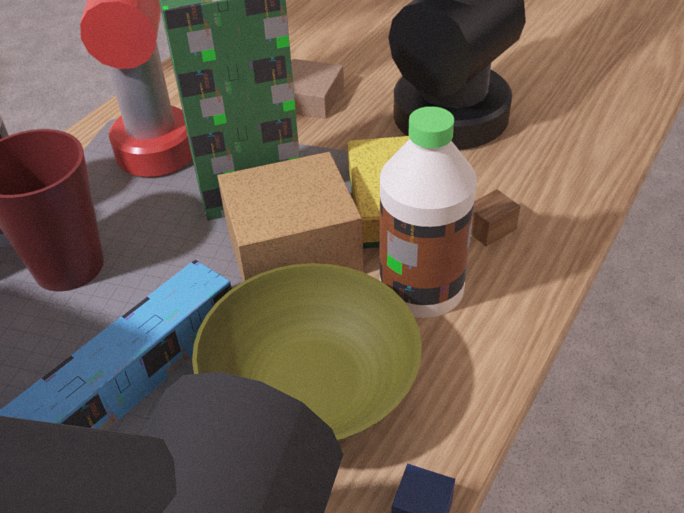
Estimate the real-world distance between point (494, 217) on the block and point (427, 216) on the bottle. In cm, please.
13.4 cm
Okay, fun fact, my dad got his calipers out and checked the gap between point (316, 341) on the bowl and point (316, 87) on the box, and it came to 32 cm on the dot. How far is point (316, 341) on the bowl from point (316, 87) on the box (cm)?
32 cm
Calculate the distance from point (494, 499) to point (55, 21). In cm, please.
219 cm
